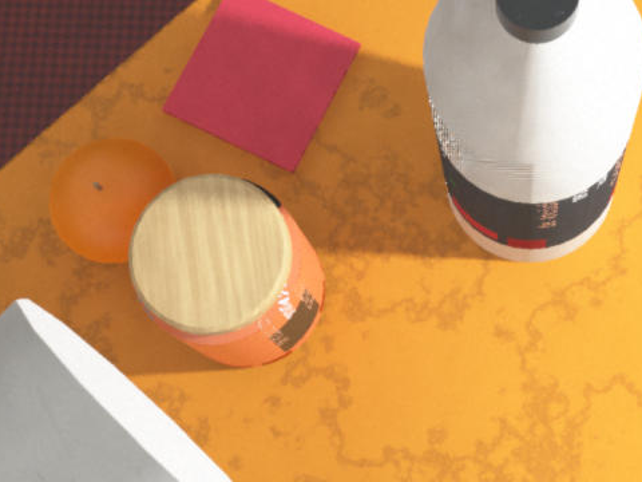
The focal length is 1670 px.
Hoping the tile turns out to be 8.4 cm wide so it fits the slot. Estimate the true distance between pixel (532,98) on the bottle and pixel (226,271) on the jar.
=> 19.7 cm
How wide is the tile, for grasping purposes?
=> 7.8 cm
